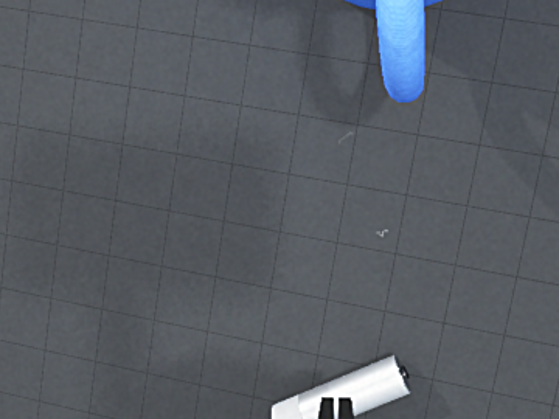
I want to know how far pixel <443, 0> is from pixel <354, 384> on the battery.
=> I'd say 137 mm.
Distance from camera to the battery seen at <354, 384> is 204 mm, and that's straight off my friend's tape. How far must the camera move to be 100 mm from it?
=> It works out to 104 mm.
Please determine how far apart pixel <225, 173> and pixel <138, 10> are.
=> I get 68 mm.
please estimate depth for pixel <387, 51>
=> The camera is 124 mm from pixel <387, 51>.
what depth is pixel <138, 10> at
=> That's 223 mm.
